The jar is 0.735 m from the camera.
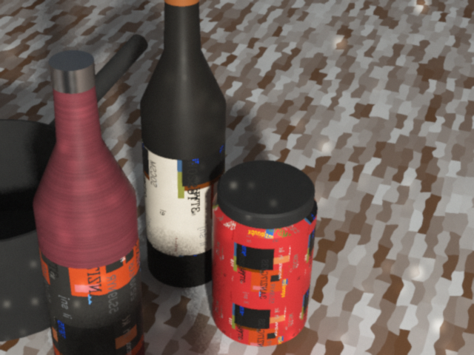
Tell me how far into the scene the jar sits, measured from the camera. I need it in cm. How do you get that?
Distance from the camera = 73.5 cm (your figure)
There's nothing to calculate: the depth is 73.5 cm.
